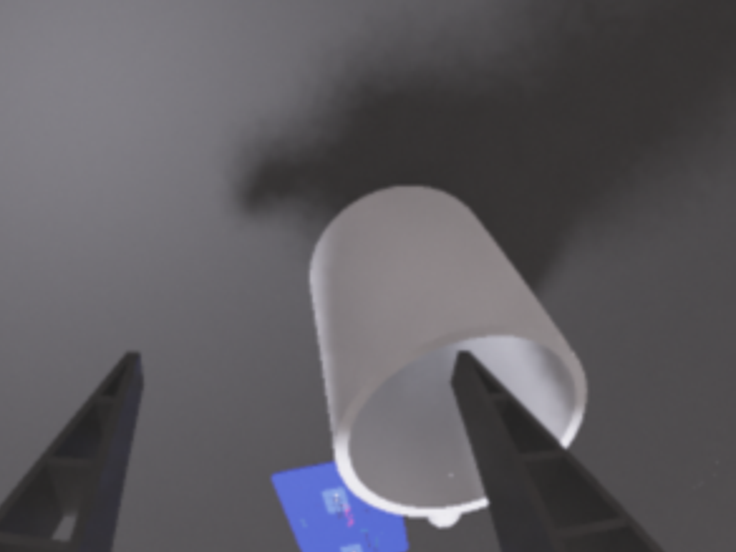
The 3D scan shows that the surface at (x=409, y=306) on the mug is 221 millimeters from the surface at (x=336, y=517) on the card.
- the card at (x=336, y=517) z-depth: 345 millimeters
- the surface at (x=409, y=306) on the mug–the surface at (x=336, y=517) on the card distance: 221 millimeters
